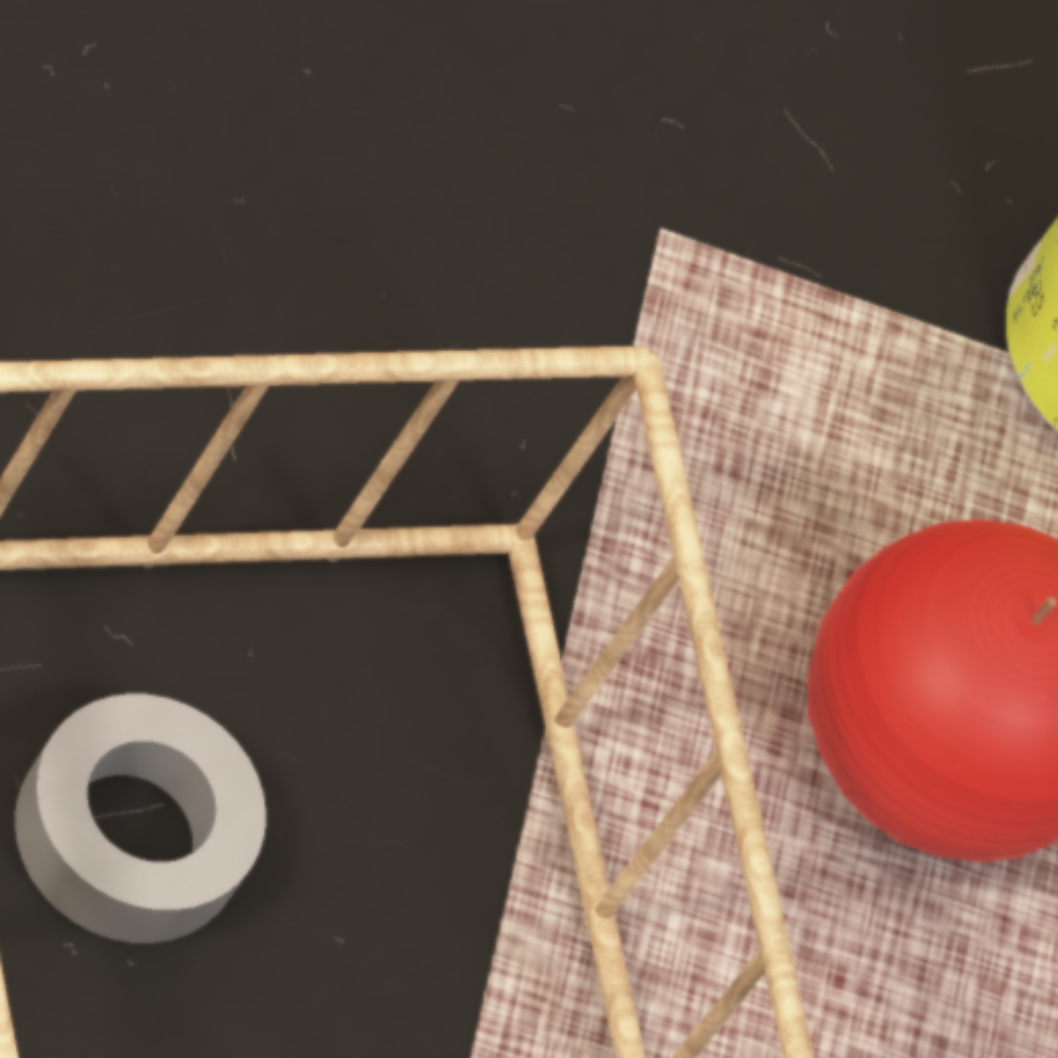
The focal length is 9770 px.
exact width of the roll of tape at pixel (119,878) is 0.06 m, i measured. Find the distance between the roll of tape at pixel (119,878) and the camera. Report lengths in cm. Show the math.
Real size ≈ 6.0 cm (your figure)
Endpoints: (41, 752), (239, 884)
Size in pixels = √((239 − 41)² + (884 − 752)²) = 238 px
Distance = focal length × real size ÷ size in pixels = 9770 × 6.0 ÷ 238 = 246.3 cm
